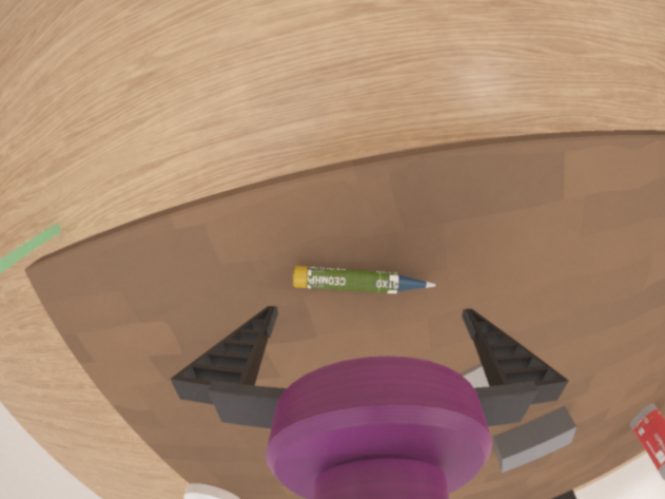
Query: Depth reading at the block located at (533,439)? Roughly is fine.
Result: 27 centimeters
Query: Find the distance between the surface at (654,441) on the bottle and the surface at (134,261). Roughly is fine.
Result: 71 centimeters
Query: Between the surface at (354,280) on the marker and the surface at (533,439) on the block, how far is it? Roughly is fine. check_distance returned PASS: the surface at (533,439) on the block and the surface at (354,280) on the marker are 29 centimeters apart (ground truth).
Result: 29 centimeters
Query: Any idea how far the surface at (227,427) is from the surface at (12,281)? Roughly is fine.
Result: 217 centimeters
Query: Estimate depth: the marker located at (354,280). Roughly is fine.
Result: 20 centimeters
